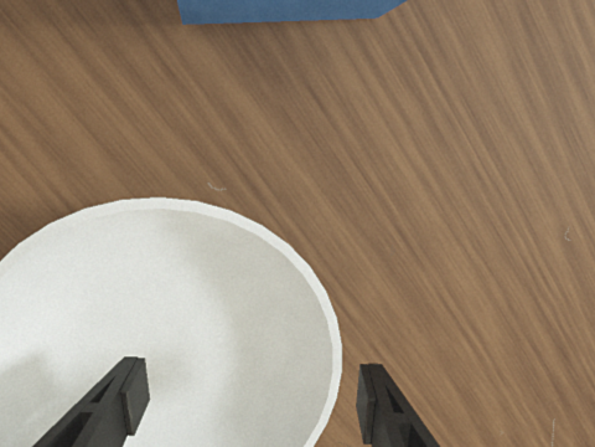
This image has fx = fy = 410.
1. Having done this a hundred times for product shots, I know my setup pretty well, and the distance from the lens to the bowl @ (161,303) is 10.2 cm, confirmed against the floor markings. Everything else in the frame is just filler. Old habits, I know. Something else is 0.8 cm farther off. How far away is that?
11 cm
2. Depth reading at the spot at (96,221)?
8.2 cm
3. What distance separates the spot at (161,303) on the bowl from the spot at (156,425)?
3.5 cm
